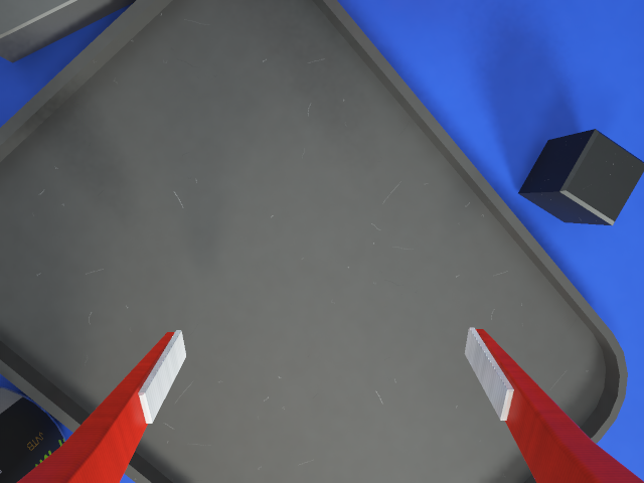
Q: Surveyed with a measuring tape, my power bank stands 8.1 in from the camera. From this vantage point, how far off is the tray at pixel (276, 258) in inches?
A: 6.3 in
